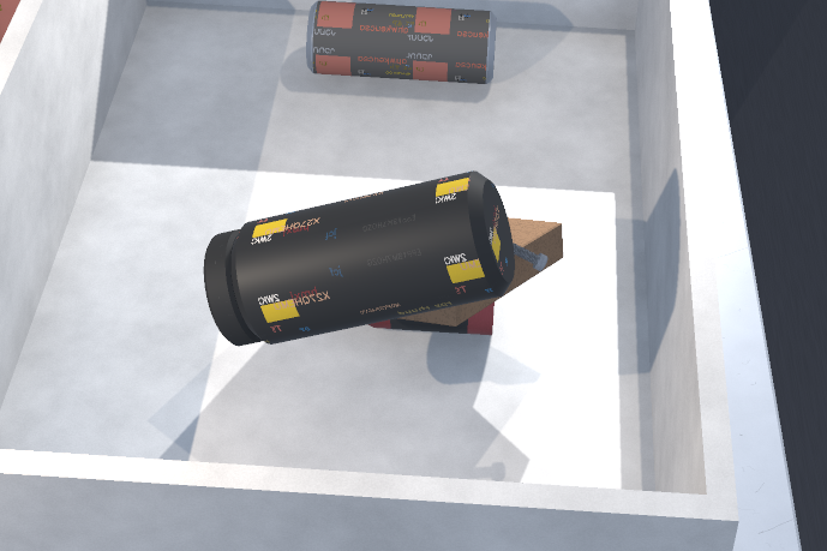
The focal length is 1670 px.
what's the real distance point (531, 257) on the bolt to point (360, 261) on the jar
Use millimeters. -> 132 mm
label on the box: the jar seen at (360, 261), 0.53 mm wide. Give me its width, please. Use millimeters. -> I think there's been a mix-up: it looks like 63 mm, not 0.53 mm.
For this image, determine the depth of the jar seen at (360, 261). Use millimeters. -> 829 mm
